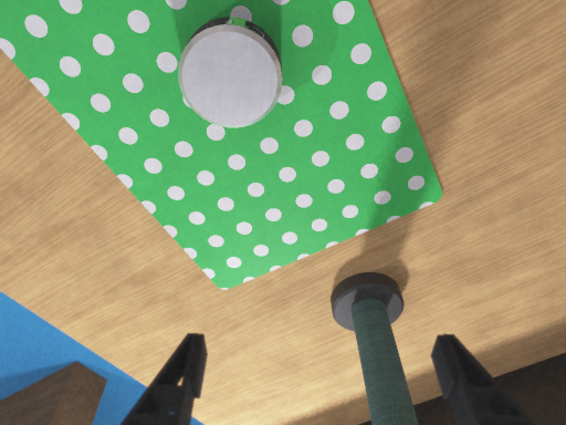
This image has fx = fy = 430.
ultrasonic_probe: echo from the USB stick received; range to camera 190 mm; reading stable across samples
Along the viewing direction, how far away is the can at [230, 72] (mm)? Around 344 mm.
